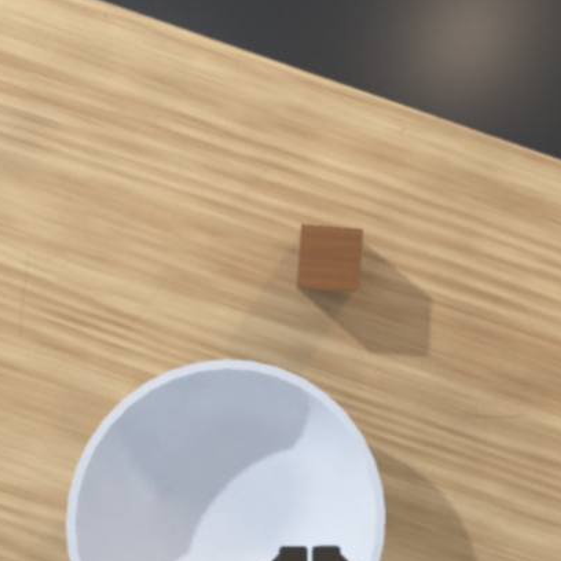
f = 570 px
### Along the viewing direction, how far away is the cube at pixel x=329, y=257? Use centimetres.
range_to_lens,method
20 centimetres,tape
20 centimeters.

